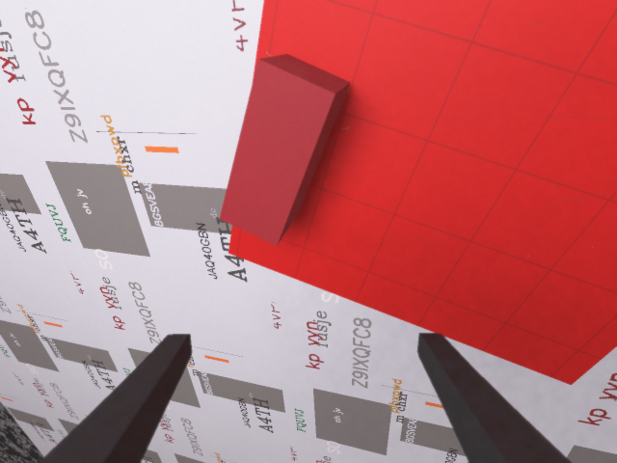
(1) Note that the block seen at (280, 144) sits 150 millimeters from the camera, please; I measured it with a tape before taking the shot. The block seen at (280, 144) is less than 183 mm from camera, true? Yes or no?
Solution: yes
